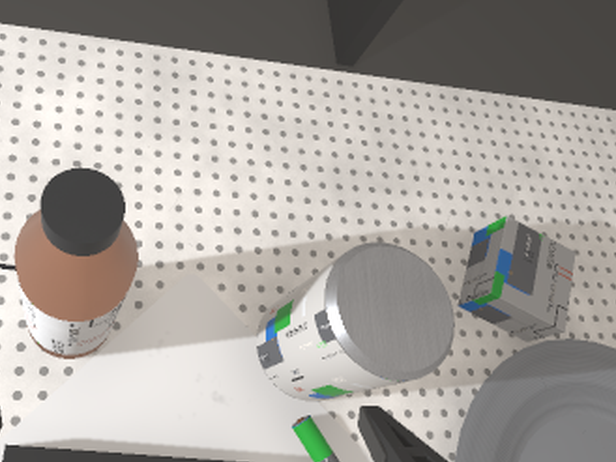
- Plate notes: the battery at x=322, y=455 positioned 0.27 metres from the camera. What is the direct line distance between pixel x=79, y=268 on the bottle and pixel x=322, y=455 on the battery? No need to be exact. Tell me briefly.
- Straight line: 0.17 metres.
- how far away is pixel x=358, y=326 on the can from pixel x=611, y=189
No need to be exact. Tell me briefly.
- I get 0.31 metres.
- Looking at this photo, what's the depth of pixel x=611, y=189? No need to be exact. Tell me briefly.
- 0.46 metres.
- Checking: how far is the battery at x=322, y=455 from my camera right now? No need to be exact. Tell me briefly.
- 0.27 metres from the camera.
